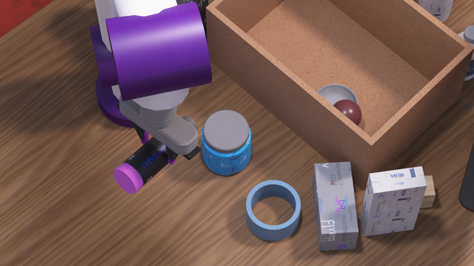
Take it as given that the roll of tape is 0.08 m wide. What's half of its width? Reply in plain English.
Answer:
It works out to 0.04 m.
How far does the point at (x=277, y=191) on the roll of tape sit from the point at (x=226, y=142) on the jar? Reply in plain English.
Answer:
I get 0.11 m.
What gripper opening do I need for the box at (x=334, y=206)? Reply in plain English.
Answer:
0.06 m
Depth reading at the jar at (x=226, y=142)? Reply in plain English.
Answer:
The depth is 1.79 m.
